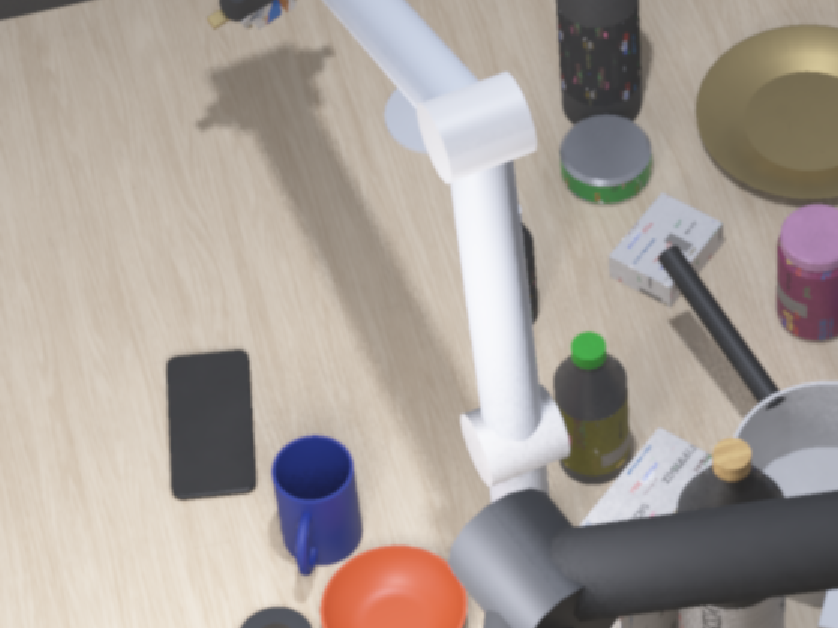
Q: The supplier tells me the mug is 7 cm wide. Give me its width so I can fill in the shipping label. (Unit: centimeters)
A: 7
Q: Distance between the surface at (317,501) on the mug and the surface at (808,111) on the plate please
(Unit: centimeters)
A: 70
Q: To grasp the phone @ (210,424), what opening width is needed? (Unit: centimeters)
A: 8
